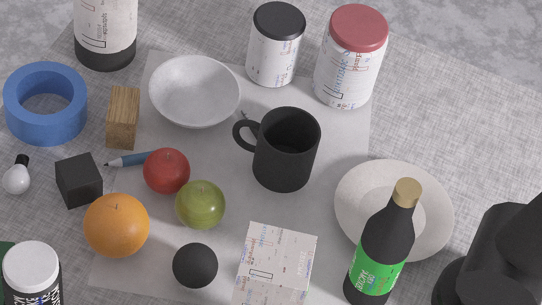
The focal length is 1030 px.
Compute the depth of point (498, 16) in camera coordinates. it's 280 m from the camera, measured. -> About 283.3 centimetres, going by the photo. Is 280 m a typo?
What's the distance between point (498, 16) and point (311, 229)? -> Just about 165 centimetres.
